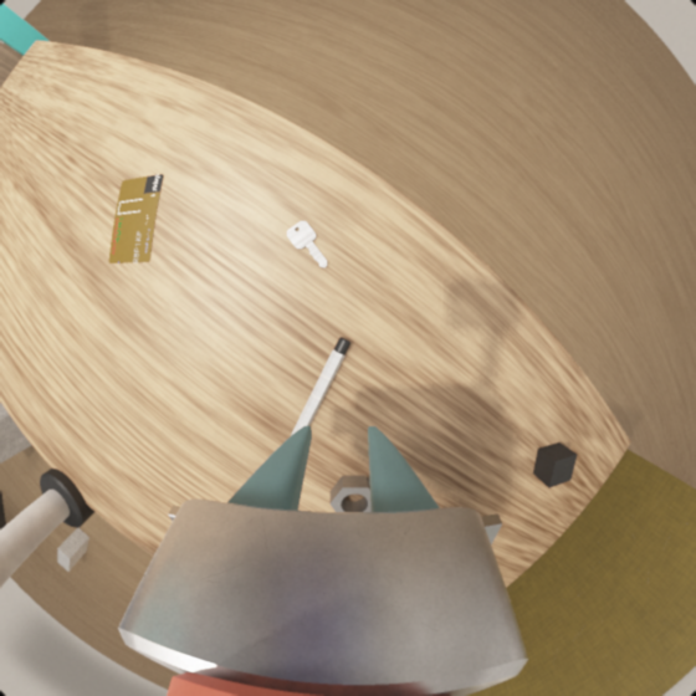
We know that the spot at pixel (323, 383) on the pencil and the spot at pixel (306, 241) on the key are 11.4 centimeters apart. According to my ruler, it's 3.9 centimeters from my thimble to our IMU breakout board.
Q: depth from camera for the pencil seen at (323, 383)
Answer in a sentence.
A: The pencil seen at (323, 383) is at a depth of 24.1 centimeters.
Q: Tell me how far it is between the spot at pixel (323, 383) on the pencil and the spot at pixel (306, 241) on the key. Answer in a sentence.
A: In the real scene, the spot at pixel (323, 383) on the pencil and the spot at pixel (306, 241) on the key are separated by 11.4 centimeters, point to point.
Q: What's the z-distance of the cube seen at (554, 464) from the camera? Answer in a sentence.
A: Relative to the camera, the cube seen at (554, 464) sits at a depth of 24.2 centimeters.
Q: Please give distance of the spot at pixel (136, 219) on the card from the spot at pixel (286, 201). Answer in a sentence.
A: The distance from the spot at pixel (136, 219) on the card to the spot at pixel (286, 201) is 14.8 centimeters.
